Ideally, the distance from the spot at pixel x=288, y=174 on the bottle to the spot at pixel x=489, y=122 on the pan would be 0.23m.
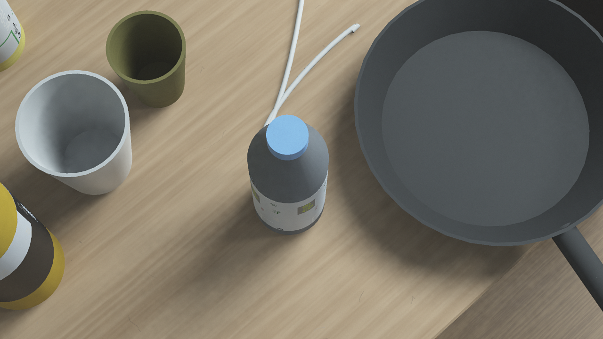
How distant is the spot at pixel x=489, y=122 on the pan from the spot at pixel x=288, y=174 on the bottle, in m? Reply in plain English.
Estimated: 0.244m.
